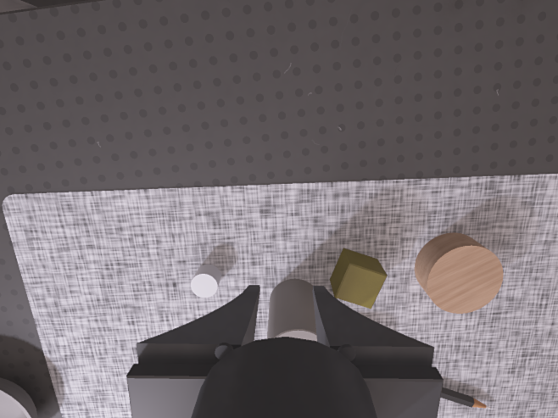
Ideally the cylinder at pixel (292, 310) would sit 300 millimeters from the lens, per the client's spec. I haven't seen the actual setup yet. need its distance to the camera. 235 millimeters
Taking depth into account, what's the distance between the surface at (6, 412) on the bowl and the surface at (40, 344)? 80 millimeters
